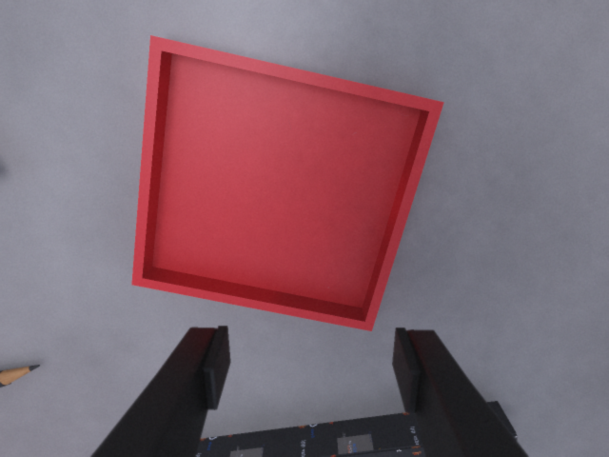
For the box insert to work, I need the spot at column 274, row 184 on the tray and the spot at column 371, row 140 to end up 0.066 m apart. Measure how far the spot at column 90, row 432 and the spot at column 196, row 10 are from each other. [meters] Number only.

0.247

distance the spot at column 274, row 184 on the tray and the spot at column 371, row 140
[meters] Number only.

0.049

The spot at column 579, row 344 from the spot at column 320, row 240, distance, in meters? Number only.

0.156

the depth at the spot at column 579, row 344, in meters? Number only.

0.221

